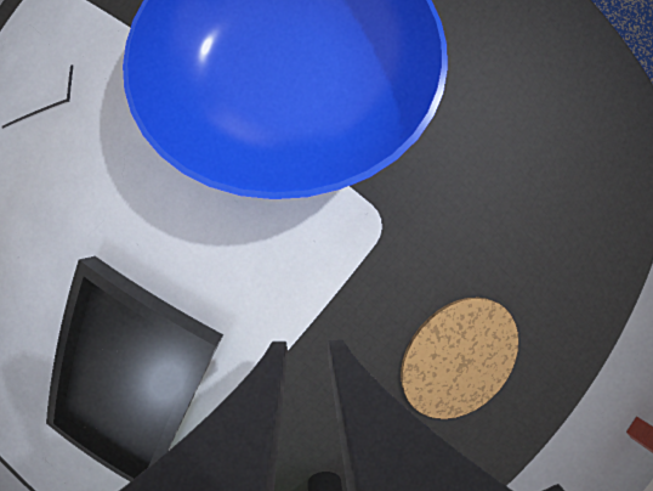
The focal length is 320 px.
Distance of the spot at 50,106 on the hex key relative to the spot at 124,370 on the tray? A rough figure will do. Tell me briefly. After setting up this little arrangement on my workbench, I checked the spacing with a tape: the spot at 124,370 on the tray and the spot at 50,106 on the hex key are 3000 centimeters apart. Roughly 20 centimeters. The 3000 centimeters figure must have the wrong number or unit.
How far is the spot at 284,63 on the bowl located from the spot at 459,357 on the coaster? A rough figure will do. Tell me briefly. Around 22 centimeters.
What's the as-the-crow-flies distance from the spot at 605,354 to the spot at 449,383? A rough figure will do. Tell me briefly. 19 centimeters or so.
